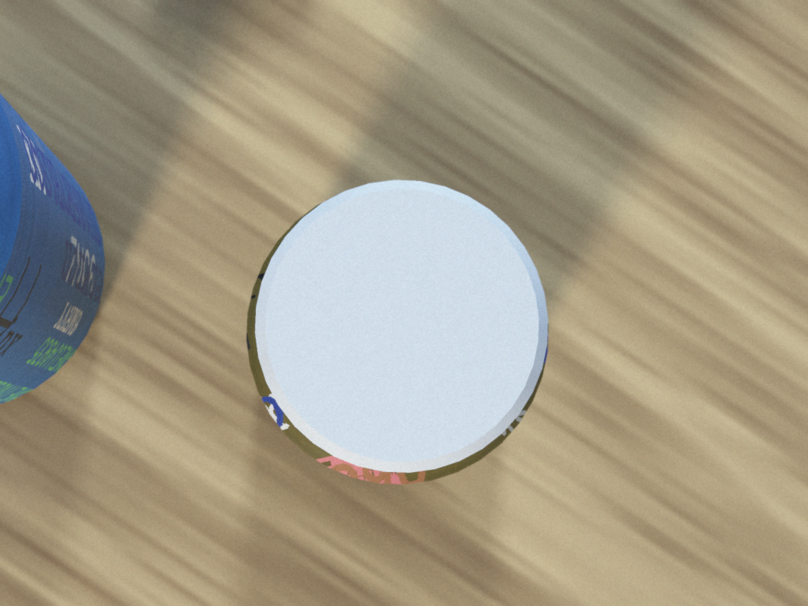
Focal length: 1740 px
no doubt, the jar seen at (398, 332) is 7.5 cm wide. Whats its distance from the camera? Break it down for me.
Physical span = 7.5 cm (as stated)
Opposite edges: (248, 353), (546, 311)
Apparent span = √((546 − 248)² + (353 − 311)²) = 301 px
Depth = focal length × physical span / apparent span = 1740 × 7.5 / 301 = 43.4 cm
